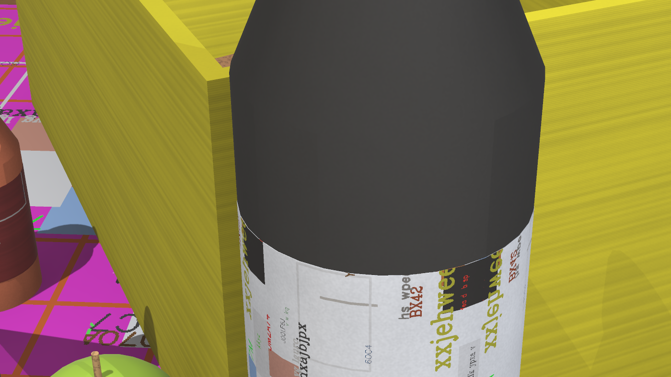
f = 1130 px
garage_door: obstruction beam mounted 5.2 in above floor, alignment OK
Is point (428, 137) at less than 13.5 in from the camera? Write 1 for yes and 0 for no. 1
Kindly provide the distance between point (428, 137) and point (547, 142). ~5.2 in.
